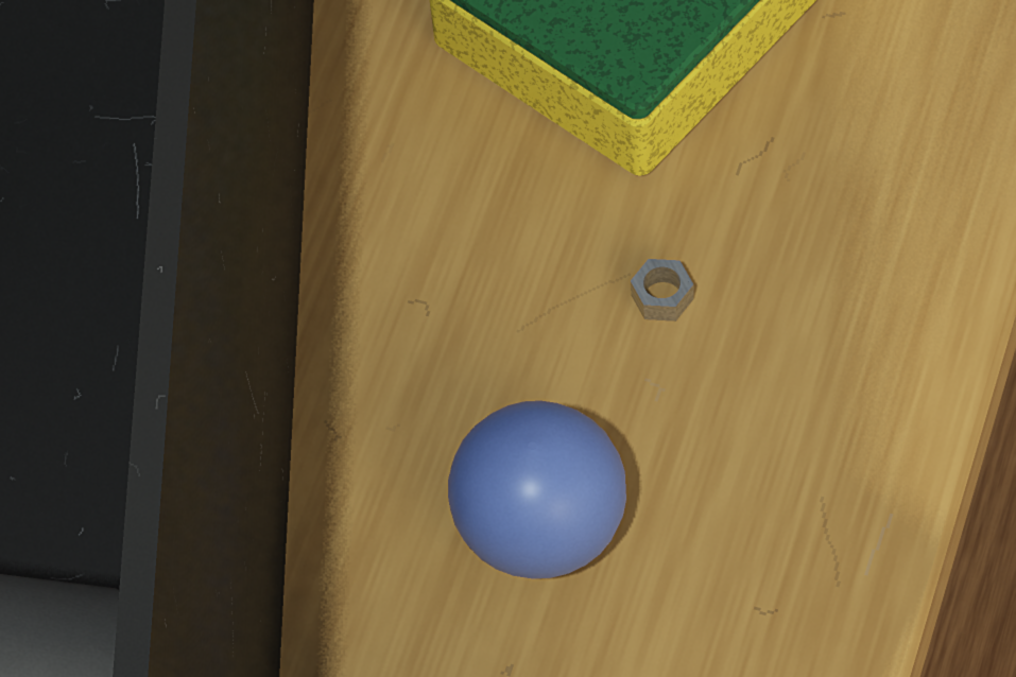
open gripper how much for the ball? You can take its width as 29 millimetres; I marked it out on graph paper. 29 millimetres
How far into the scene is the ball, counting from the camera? about 580 millimetres
